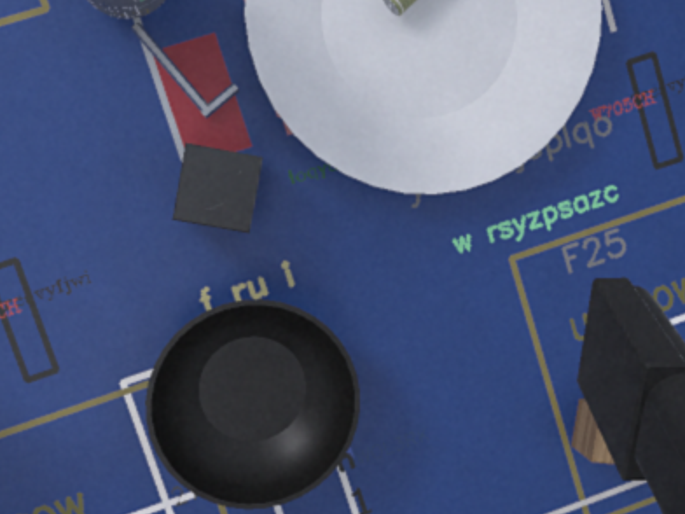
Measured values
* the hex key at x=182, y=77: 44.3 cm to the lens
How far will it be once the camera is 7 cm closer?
37.3 cm
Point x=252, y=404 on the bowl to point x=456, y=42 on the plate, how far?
24.7 cm
